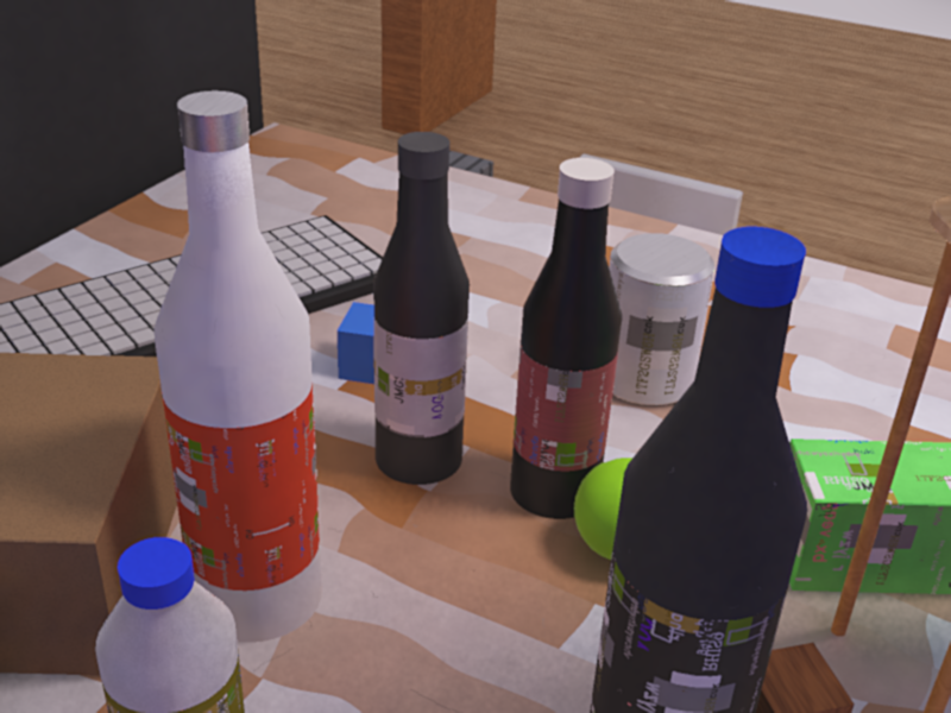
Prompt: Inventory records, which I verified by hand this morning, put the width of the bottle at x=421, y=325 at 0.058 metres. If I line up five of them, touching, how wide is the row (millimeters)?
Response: 290

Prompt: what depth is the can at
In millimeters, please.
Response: 799

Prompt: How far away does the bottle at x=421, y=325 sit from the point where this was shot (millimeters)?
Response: 691

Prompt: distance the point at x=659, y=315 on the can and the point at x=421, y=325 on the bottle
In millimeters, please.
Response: 195

